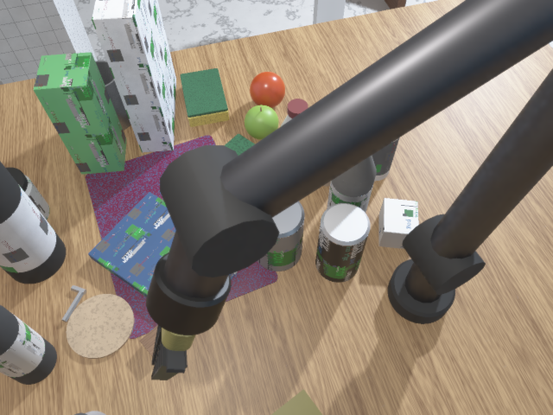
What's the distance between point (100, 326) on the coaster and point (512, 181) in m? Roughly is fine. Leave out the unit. 0.56
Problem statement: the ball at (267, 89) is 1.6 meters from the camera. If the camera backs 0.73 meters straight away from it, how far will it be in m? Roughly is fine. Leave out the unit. 2.33
